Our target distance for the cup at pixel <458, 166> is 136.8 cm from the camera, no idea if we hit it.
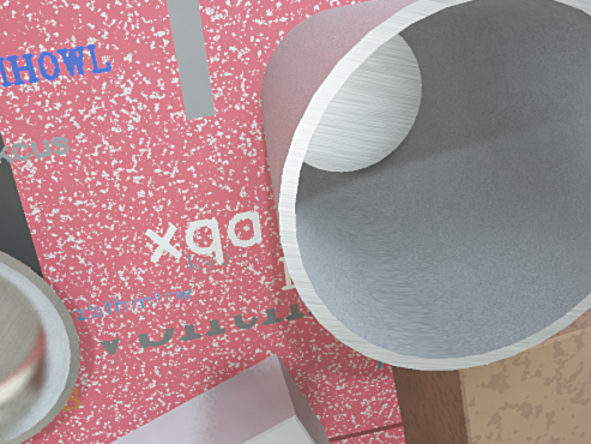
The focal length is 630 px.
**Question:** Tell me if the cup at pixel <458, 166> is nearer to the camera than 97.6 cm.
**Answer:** yes

